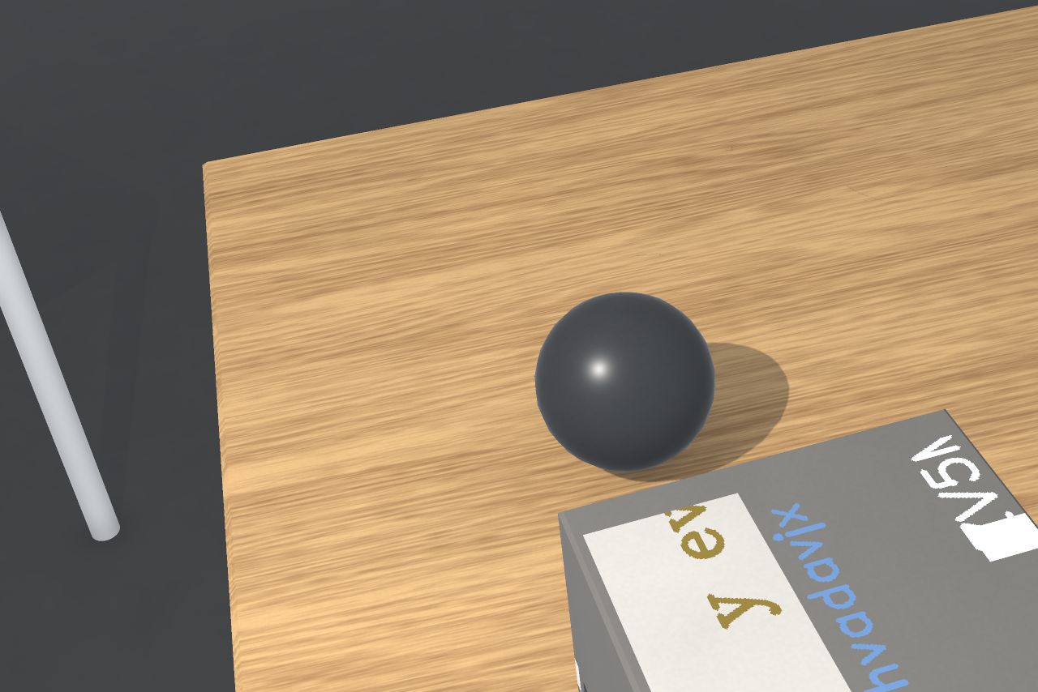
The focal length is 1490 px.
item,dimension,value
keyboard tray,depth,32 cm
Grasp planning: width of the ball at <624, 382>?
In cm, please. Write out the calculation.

Distance from the camera ≈ 34.5 cm
Opposite edges: (559, 442), (690, 320)
Size in pixels = √((690 − 559)² + (442 − 320)²) = 179 px
Real size = distance from the camera × size in pixels / focal length = 34.5 × 179 / 1490 = 4.1 cm
